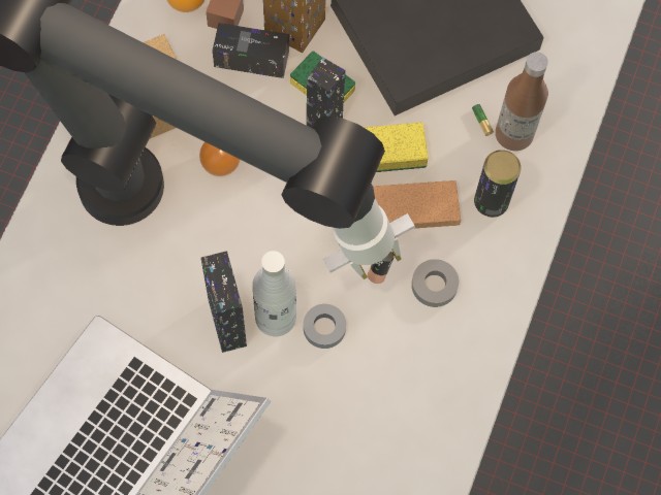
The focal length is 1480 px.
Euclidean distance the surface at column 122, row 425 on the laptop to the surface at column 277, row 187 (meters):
0.43
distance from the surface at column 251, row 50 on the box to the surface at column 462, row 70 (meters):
0.32
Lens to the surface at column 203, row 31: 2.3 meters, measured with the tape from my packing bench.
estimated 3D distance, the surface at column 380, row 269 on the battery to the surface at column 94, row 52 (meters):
0.53
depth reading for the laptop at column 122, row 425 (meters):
2.06
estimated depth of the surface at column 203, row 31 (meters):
2.3
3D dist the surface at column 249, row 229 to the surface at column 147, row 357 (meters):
0.25
